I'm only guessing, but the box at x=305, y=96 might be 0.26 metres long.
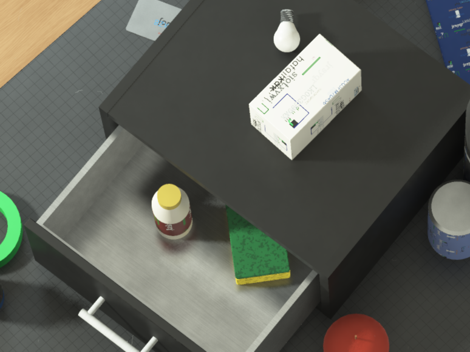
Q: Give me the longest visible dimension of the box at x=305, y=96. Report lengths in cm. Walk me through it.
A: Depth ≈ 452.1 cm
Opposite edges: (265, 137), (345, 56)
Apparent span = √((345 - 265)² + (137 - 56)²) = 114 px
Focal length ≈ 3680 px
Real span = depth × apparent span / focal length = 452.1 × 114 / 3680 = 14.0 cm
